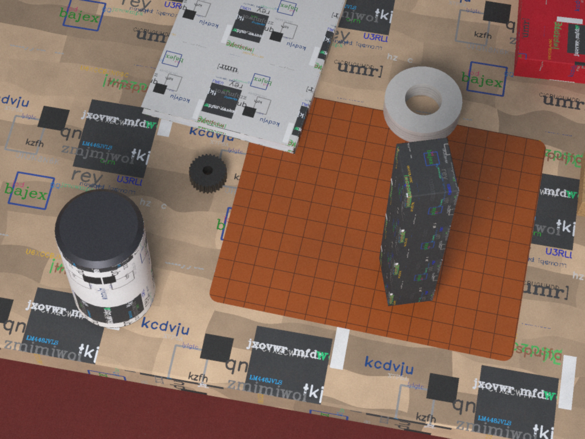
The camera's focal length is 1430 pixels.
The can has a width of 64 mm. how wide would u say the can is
64 mm

